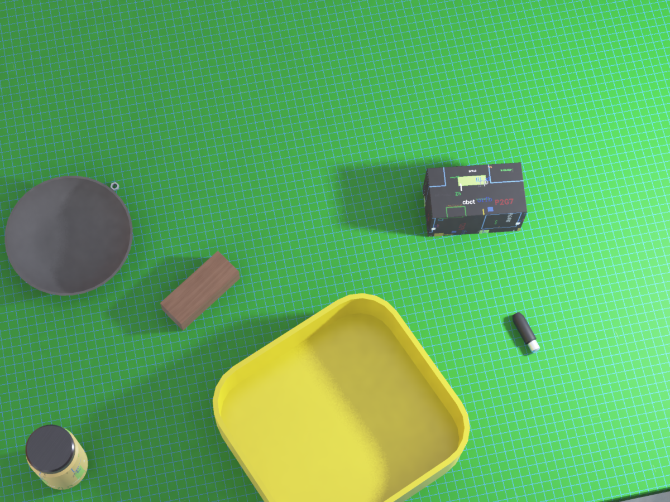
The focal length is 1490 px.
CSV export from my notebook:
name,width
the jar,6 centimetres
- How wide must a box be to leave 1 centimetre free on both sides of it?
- 8 centimetres
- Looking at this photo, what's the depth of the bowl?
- 194 centimetres
